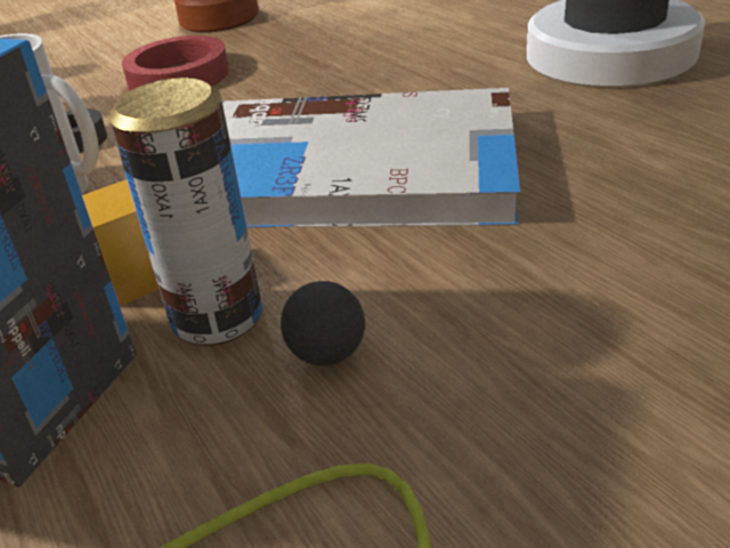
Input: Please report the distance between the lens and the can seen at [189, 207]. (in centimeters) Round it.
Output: 36 centimeters
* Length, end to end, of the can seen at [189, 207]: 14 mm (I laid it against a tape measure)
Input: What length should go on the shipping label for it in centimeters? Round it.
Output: About 14 centimeters, going by the photo. Is 14 mm a typo?
